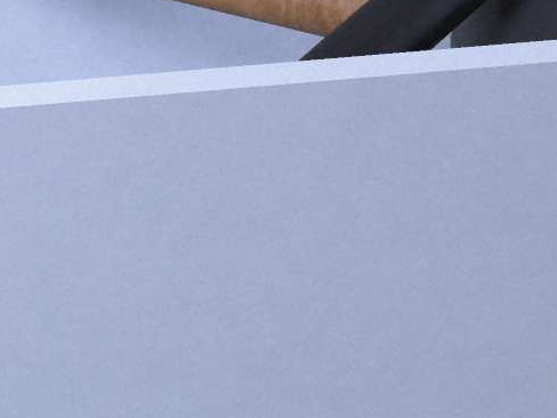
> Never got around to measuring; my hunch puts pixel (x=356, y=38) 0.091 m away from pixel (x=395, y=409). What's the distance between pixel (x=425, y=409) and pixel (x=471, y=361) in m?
0.023
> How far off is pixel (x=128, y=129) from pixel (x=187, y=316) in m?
0.068
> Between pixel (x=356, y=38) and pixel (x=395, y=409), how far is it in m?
0.139
